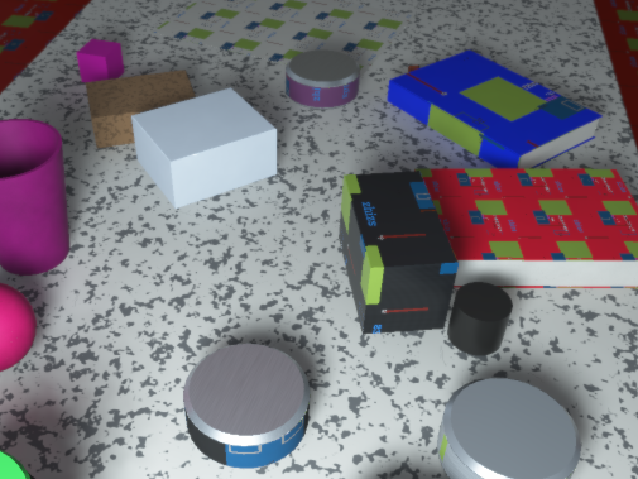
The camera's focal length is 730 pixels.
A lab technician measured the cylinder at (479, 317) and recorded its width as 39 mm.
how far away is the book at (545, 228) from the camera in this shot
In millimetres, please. 612 mm
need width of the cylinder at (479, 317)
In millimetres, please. 39 mm
